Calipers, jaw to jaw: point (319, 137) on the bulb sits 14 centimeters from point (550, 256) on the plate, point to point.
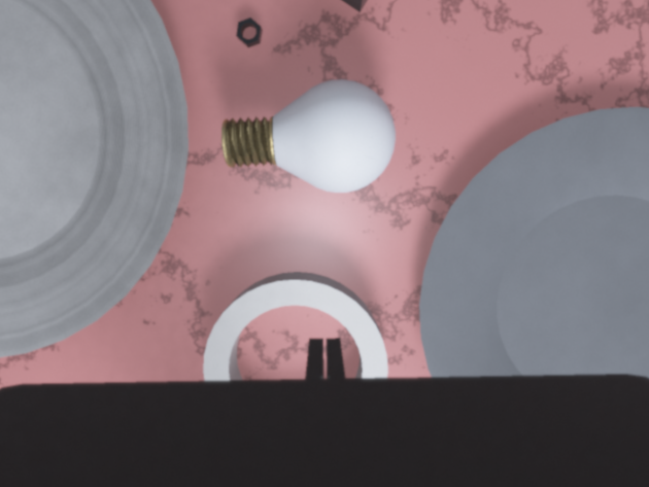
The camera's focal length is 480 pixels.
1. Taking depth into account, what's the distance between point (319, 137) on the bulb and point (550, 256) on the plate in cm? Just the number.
14
